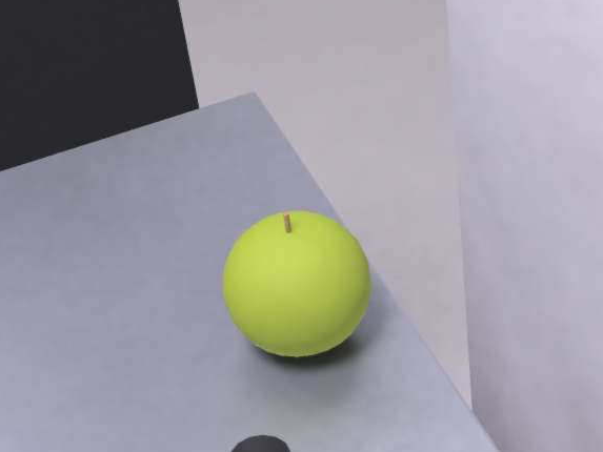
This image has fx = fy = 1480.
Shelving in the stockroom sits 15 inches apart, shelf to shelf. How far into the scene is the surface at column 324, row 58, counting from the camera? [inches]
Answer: Around 92.6 inches.
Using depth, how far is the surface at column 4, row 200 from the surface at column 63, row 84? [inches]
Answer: Around 10.2 inches.
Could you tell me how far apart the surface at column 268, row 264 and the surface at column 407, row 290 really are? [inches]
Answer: Around 51 inches.
